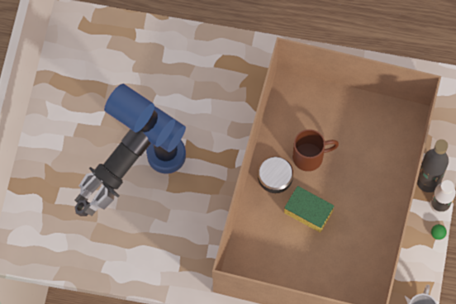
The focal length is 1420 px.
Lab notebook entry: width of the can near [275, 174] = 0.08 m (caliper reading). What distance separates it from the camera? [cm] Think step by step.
True span ≈ 8.0 cm (from the question)
Opposite edges: (258, 174), (292, 174)
Span in the image = 292 − 258 = 34 px
Distance from the camera = focal length × true span / span in the image = 1420 × 8.0 / 34 = 334.1 cm
